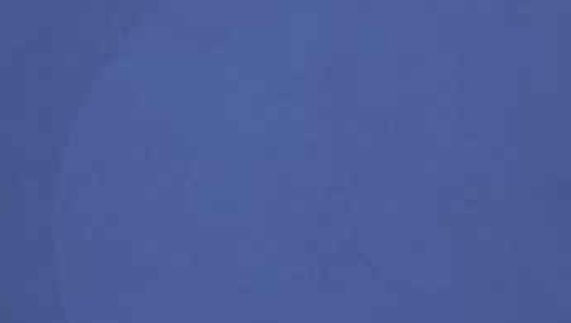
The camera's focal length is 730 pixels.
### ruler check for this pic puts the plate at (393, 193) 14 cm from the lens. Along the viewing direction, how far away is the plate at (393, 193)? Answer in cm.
14 cm

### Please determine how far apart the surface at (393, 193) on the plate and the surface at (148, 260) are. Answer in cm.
about 4.9 cm

